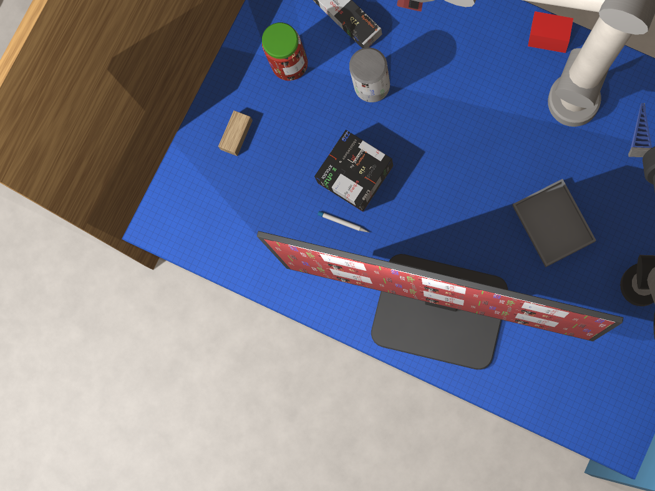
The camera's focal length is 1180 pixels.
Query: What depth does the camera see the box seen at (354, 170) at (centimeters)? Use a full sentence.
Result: The distance between the lens and the box seen at (354, 170) is 207 centimeters.
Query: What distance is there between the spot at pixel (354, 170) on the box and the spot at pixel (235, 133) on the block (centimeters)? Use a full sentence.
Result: The Euclidean distance from the spot at pixel (354, 170) on the box to the spot at pixel (235, 133) on the block measures 23 centimeters.
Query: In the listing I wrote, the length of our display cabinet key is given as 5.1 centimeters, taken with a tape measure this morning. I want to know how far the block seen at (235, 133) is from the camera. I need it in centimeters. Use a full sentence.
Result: The scene depth at the block seen at (235, 133) is 212 centimeters.
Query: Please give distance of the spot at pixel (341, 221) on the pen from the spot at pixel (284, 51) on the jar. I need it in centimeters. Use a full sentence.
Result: In the real scene, the spot at pixel (341, 221) on the pen and the spot at pixel (284, 51) on the jar are separated by 32 centimeters, point to point.
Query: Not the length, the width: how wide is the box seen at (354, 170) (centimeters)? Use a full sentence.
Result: The span of the box seen at (354, 170) from edge to edge is 11 centimeters.
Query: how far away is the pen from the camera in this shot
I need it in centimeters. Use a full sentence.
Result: The distance between the lens and the pen is 211 centimeters.
